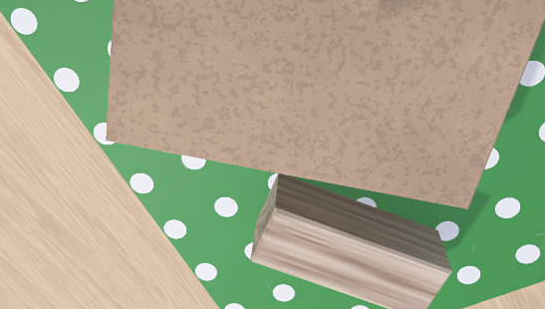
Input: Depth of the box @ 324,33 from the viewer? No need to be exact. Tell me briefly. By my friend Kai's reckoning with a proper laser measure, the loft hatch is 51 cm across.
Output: Somewhere near 20 cm.
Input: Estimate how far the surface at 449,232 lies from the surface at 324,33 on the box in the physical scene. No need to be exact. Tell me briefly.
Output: 14 cm
